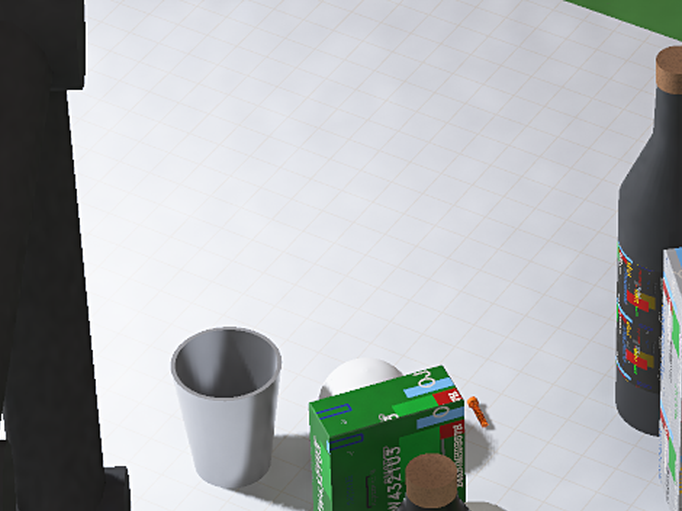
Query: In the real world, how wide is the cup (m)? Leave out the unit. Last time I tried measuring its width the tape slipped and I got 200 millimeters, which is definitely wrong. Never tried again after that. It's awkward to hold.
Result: 0.06
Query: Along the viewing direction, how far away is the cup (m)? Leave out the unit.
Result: 2.94
